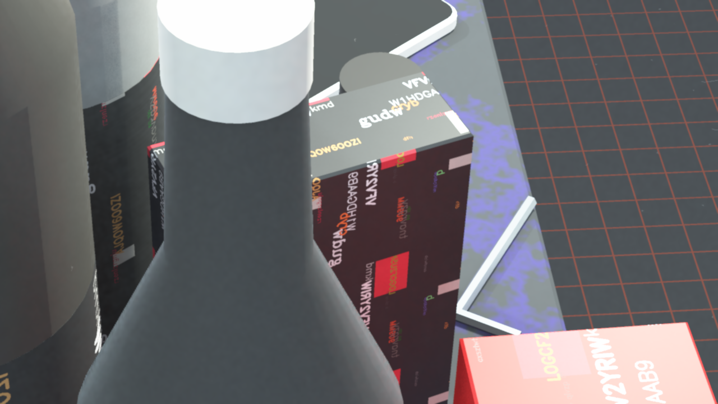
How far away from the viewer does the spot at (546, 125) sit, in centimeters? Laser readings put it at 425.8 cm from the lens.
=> 425.8 cm.
